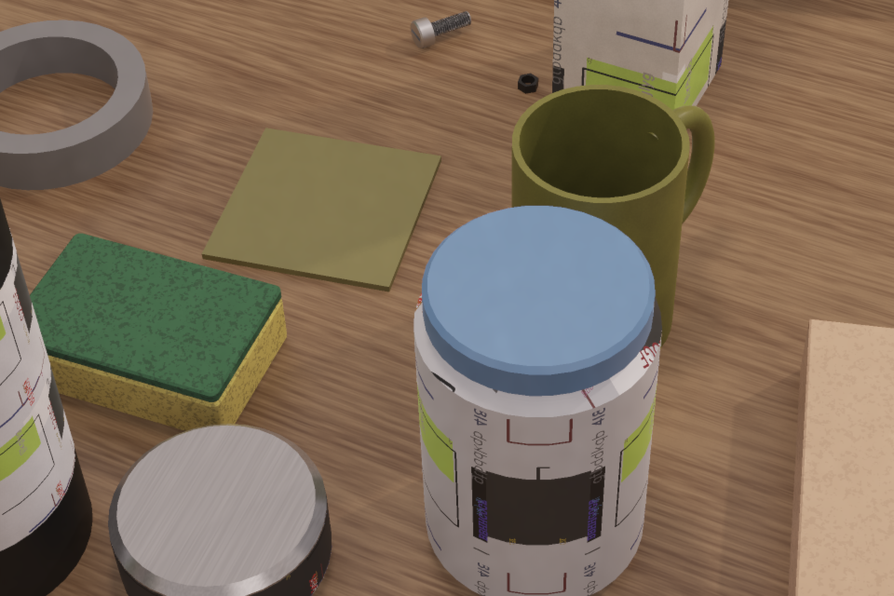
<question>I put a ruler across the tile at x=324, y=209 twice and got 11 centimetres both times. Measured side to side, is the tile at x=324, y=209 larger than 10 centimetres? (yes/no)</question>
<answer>Yes</answer>
